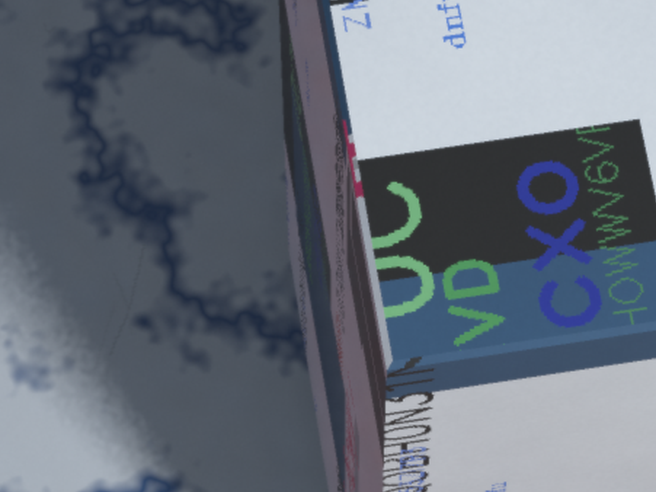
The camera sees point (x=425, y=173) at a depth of 0.4 m.
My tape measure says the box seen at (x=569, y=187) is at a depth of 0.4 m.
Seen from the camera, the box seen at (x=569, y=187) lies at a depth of 0.4 m.
